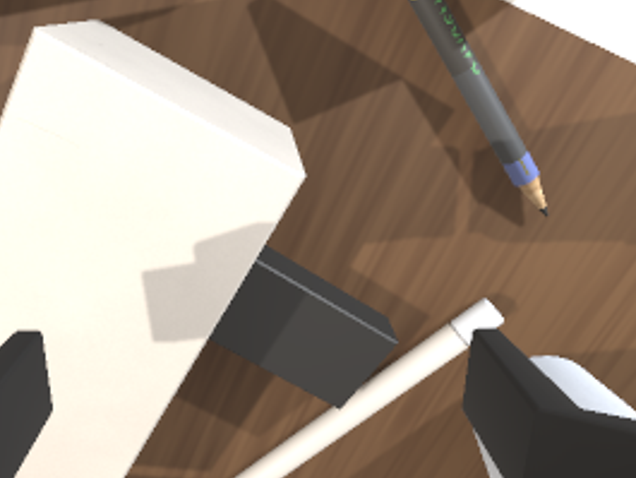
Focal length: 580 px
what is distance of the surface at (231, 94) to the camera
170 millimetres
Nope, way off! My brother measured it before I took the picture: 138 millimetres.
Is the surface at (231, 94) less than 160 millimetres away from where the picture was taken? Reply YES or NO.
YES
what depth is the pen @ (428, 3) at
130 millimetres
